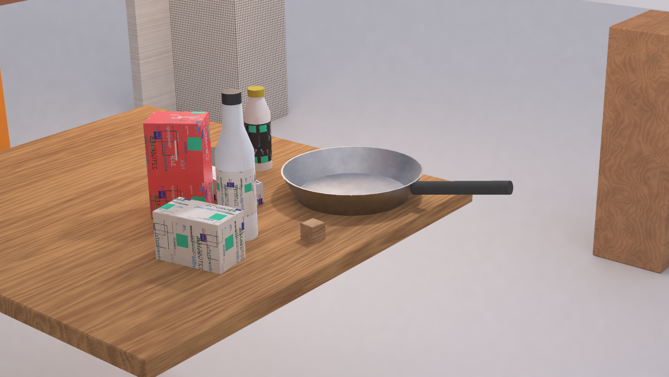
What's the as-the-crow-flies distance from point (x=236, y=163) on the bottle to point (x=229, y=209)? Around 0.08 metres
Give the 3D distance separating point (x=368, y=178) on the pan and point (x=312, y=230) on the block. Around 0.28 metres
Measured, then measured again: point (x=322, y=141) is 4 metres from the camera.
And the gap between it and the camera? 4 metres
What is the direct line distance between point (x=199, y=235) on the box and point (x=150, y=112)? Around 0.81 metres
